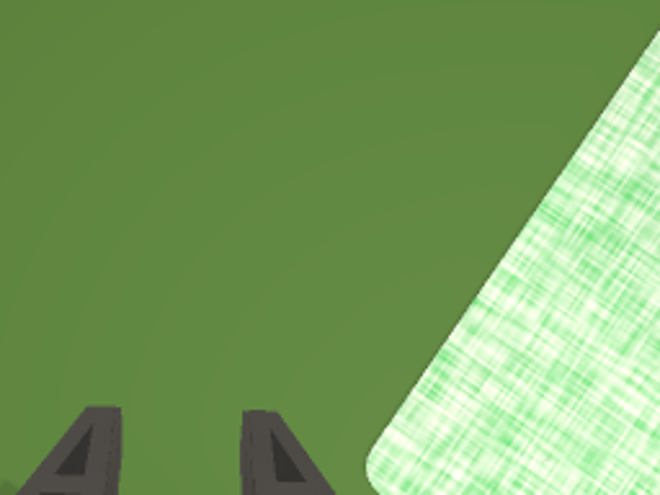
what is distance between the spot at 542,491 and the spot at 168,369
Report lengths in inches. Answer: Straight line: 4 inches.
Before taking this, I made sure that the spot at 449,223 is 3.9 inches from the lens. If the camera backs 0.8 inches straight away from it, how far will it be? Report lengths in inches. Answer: It works out to 4.7 inches.
